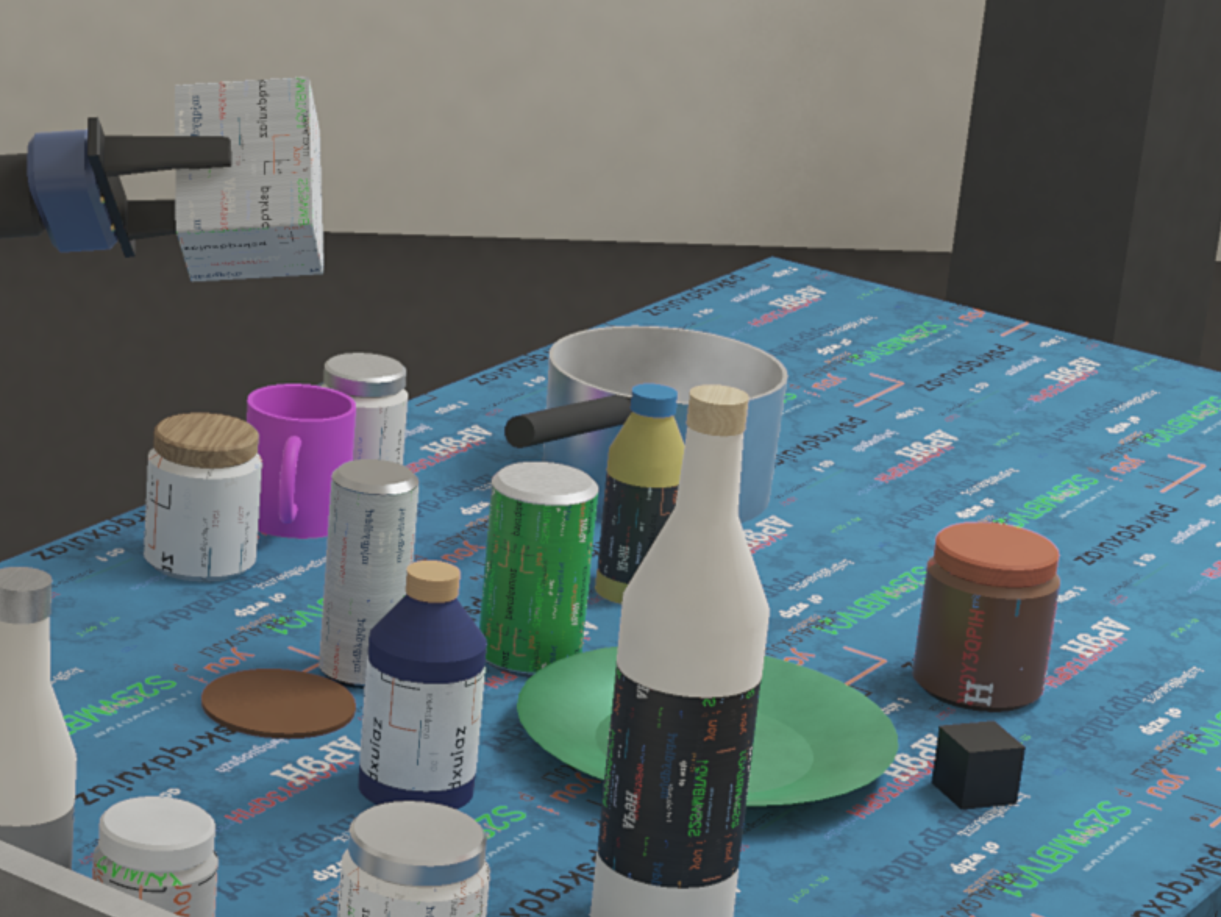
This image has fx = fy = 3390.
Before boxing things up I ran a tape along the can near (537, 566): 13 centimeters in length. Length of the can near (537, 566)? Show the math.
Real size: about 13.0 cm (from the question)
There's nothing to calculate: the length is 13.0 cm.
